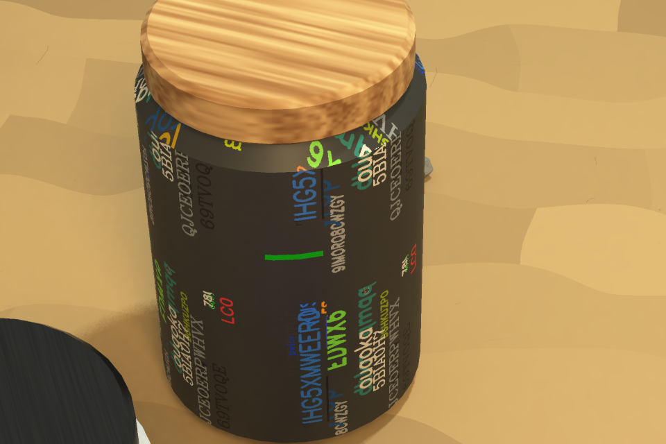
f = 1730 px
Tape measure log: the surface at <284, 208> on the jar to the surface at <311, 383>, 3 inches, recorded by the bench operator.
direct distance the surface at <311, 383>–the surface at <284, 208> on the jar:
3 inches
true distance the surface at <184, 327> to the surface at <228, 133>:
3.5 inches
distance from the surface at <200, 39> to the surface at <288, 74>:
1.3 inches
